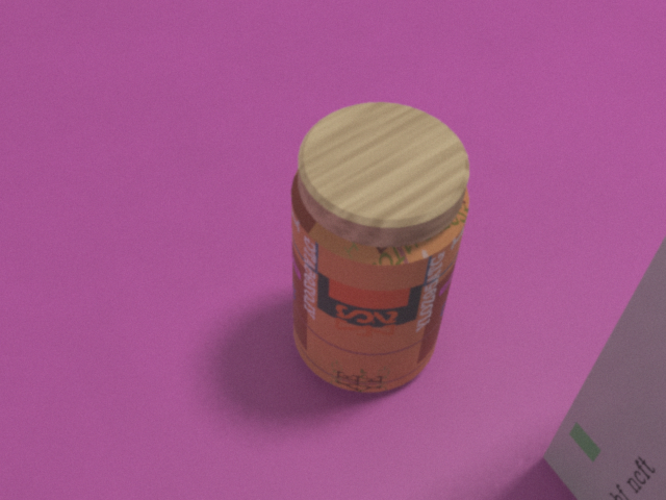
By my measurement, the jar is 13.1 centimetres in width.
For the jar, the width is 13.1 centimetres.
